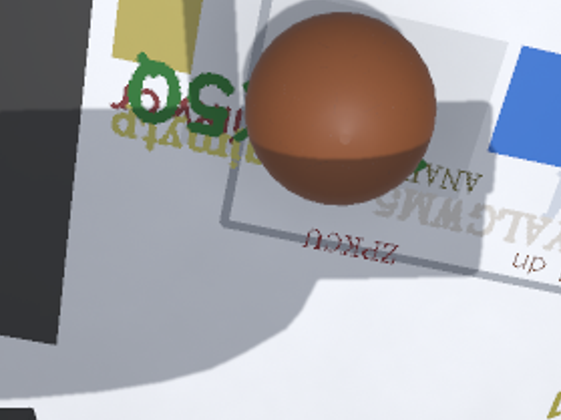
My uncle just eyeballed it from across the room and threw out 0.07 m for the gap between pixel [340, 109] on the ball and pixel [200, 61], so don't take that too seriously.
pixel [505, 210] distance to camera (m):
0.31
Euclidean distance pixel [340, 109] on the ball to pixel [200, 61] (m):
0.08
